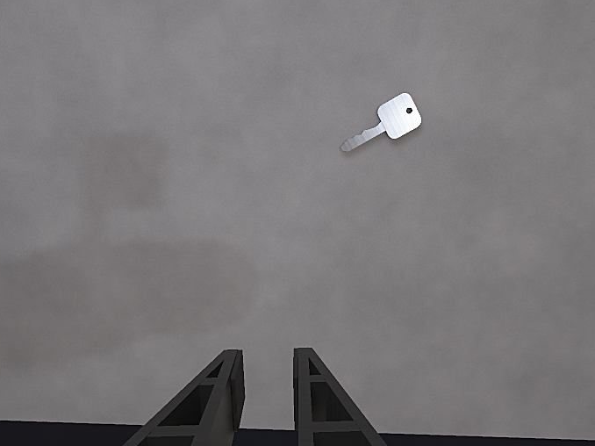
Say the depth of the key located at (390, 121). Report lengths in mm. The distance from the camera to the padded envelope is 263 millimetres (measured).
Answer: 239 millimetres
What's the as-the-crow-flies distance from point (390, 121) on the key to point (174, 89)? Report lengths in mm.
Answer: 136 millimetres
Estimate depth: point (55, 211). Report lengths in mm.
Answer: 253 millimetres
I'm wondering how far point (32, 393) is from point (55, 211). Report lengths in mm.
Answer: 139 millimetres
